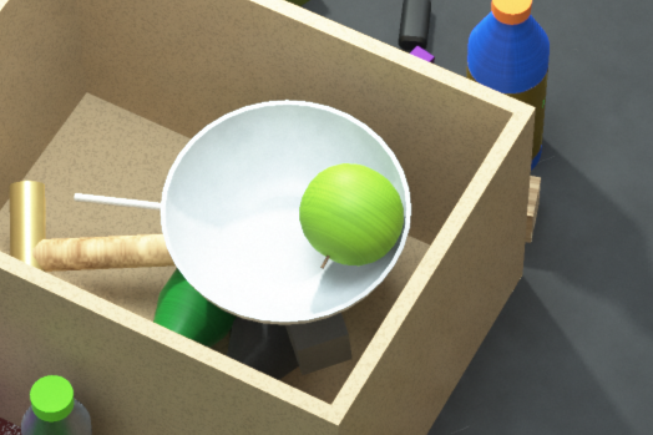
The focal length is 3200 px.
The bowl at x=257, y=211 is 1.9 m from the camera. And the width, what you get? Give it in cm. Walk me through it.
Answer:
Distance ≈ 190.0 cm (given)
Edges: (202, 294), (368, 128)
Apparent size = √((368 − 202)² + (294 − 128)²) = 235 px
True size = distance × apparent size / focal length = 190.0 × 235 / 3200 = 14.0 cm
